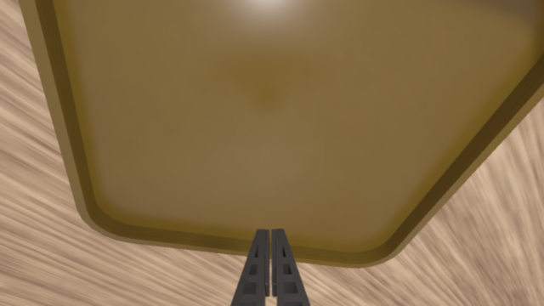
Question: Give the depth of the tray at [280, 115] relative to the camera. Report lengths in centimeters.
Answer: The camera sees the tray at [280, 115] at a depth of 16.7cm.

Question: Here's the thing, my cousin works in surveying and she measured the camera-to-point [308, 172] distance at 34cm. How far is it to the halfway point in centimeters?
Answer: Going by the figure you gave, it's 17cm.

